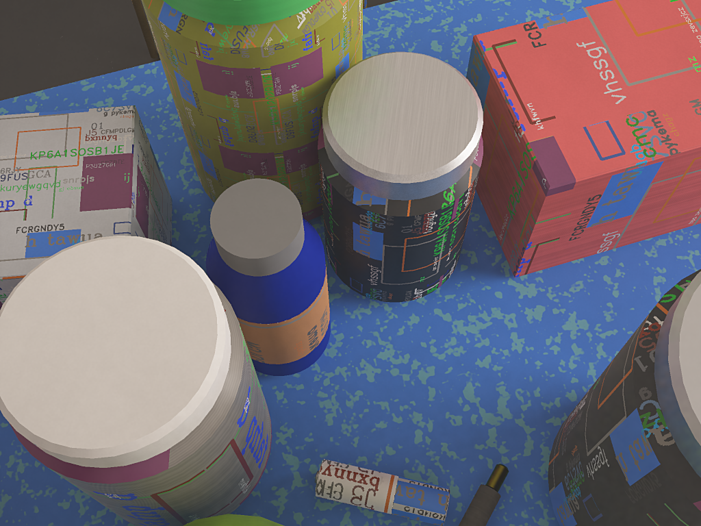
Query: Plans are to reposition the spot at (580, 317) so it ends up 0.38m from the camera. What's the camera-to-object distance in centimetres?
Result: 36.1
